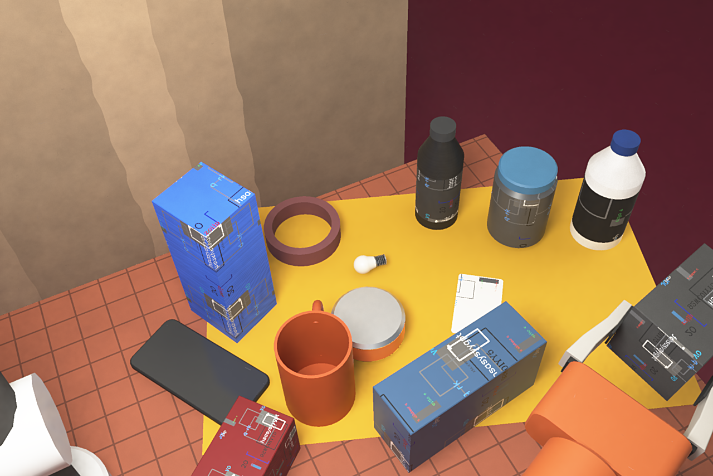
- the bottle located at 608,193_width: 6.3 cm
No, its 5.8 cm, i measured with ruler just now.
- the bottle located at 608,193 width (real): 5.8 cm
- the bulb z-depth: 84.7 cm
